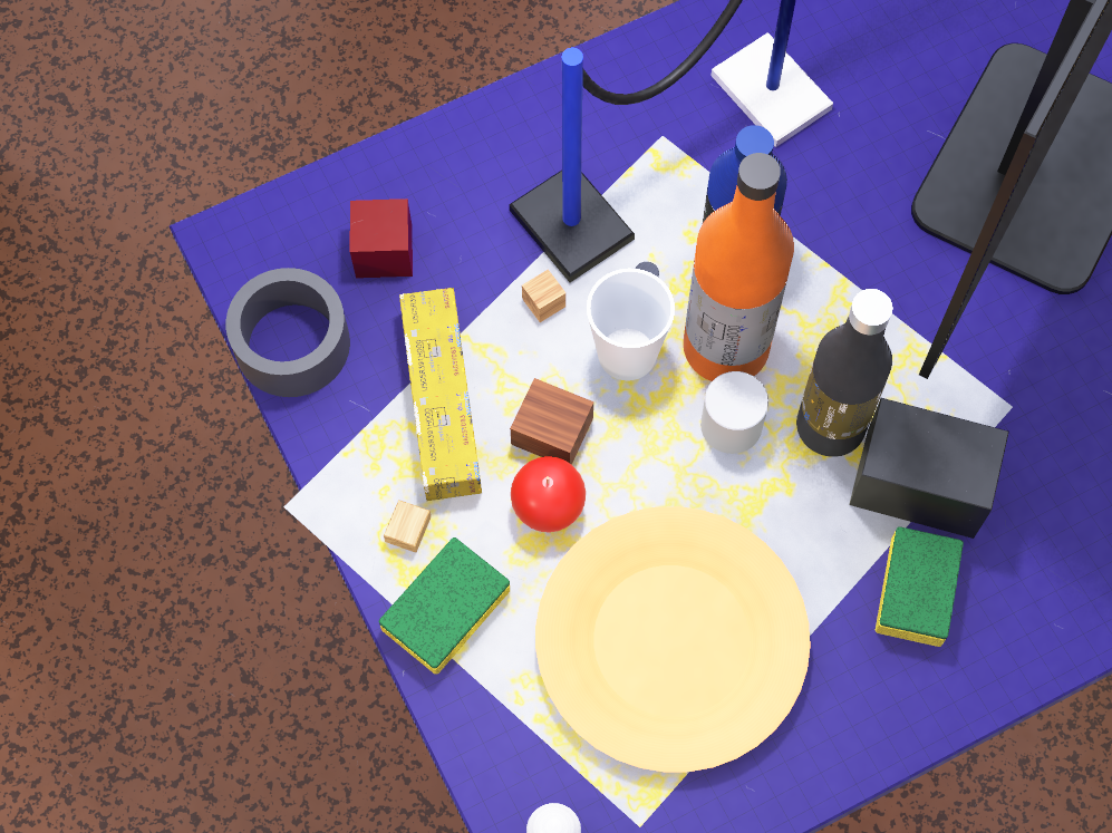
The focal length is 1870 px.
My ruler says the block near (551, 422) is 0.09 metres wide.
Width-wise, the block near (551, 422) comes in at 0.09 metres.
